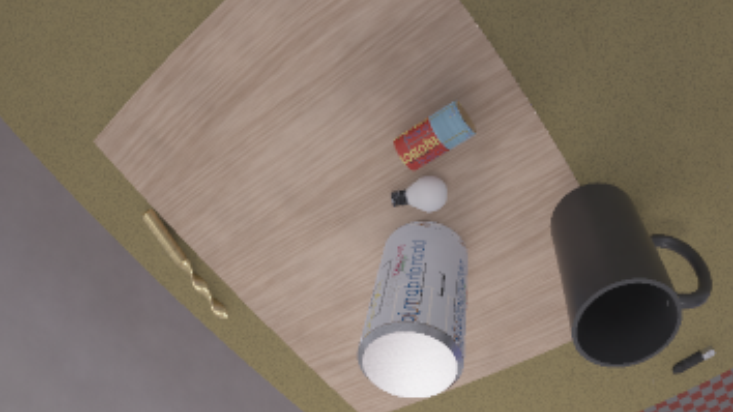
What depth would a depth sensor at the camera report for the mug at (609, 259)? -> 0.283 meters
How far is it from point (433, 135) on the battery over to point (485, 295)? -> 0.155 meters
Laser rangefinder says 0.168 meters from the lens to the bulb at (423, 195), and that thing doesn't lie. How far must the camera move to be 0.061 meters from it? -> 0.107 meters
